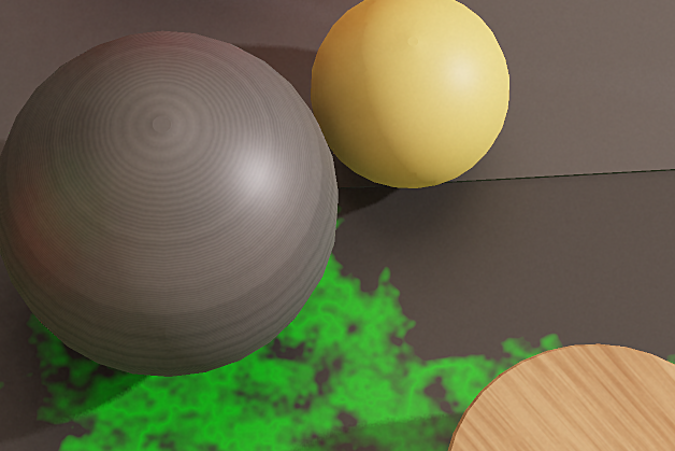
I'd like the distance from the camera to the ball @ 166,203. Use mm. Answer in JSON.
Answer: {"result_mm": 763}
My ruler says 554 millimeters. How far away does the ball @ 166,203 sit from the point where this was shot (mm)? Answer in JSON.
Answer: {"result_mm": 554}
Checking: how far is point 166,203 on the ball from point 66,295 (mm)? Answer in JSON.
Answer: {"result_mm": 20}
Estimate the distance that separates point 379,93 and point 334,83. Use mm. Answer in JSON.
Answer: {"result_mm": 8}
